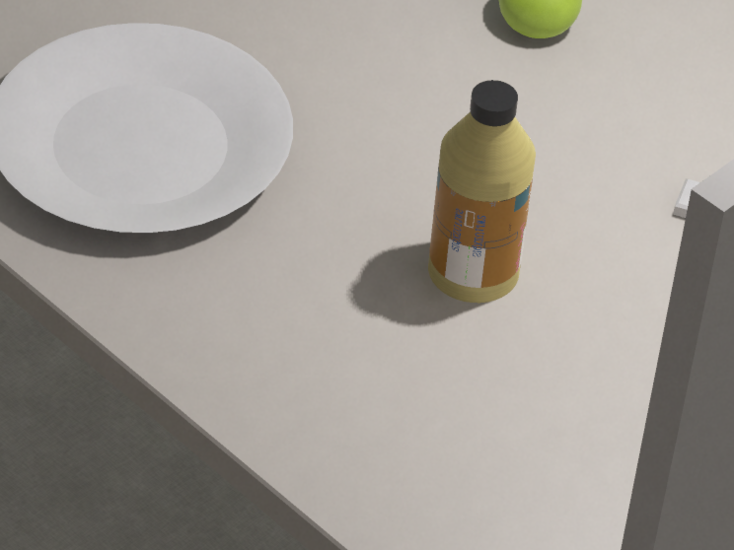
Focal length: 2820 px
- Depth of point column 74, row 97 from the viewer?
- 2.02 meters.
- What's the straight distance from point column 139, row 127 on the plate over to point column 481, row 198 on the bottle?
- 0.29 meters.
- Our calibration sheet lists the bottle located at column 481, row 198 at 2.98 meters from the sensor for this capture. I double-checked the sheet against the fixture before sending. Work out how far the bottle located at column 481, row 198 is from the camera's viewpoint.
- 2.98 meters.
